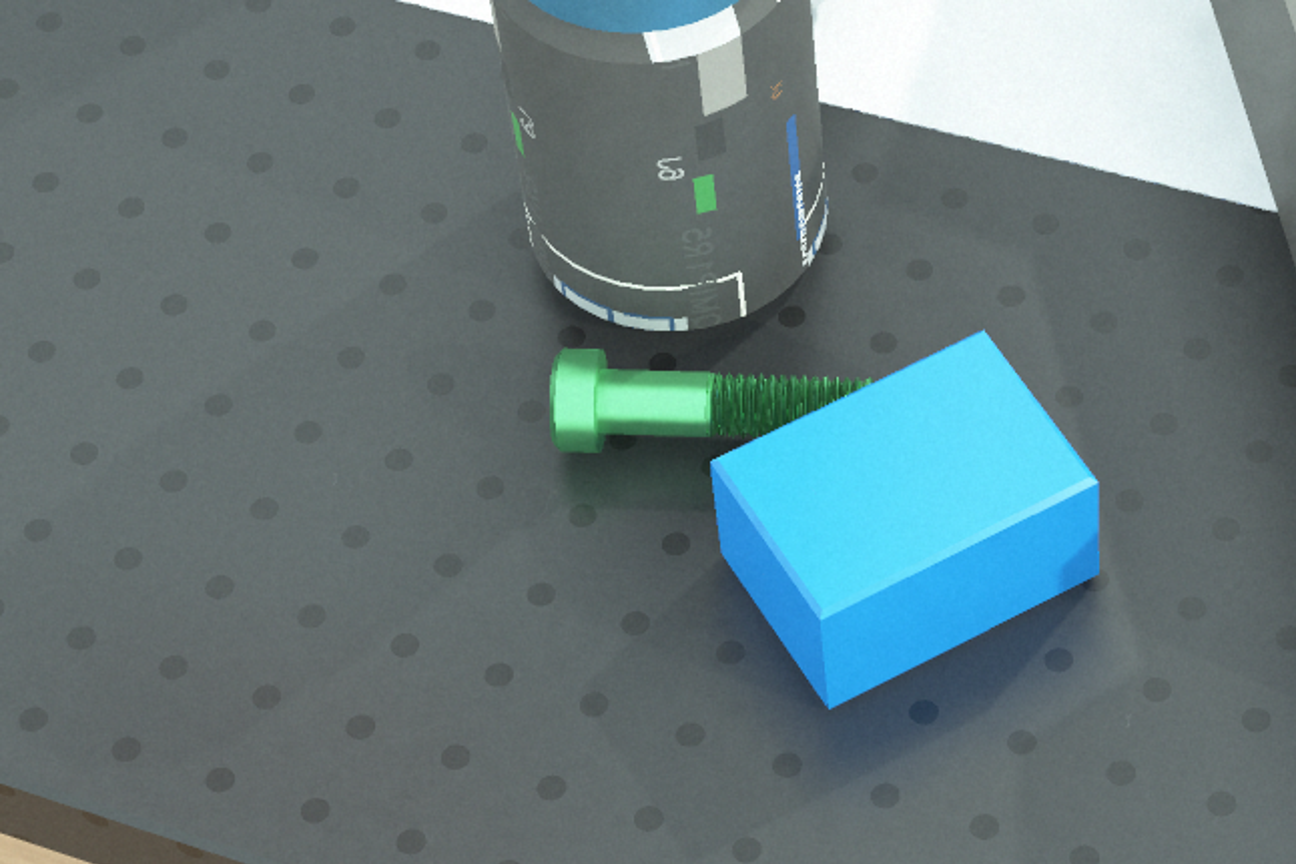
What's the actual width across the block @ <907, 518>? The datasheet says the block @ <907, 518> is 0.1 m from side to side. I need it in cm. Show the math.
Actual size = 10.0 cm (from the question)
Answer: 10.0 cm
